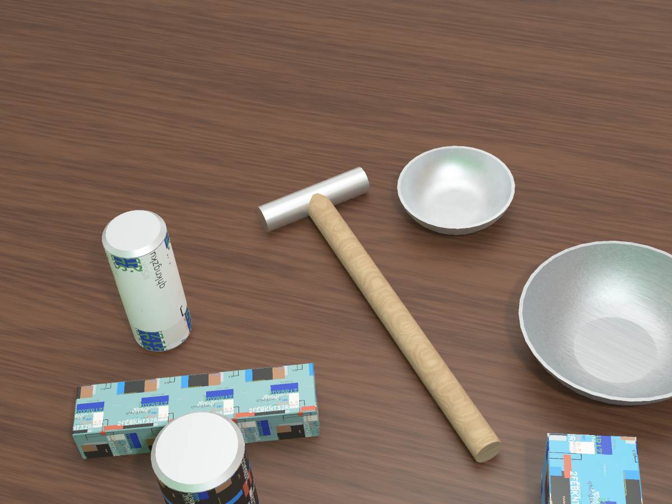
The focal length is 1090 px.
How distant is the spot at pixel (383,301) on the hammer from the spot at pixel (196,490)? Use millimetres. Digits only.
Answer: 285
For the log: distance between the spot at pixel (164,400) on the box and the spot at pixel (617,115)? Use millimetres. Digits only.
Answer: 565
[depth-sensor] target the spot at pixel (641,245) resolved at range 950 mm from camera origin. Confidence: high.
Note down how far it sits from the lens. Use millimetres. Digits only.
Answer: 950
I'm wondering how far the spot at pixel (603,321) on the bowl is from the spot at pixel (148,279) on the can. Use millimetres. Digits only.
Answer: 395
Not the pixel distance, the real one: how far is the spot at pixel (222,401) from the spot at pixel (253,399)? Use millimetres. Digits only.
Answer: 26
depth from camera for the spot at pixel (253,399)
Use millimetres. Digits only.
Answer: 885
